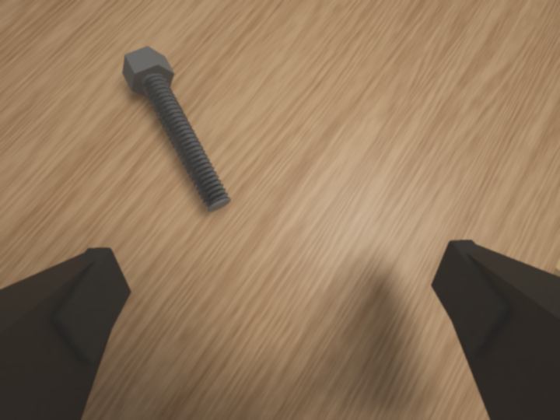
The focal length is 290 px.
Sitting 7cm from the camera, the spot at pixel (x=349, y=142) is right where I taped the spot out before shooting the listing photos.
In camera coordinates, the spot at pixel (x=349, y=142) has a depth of 7cm.
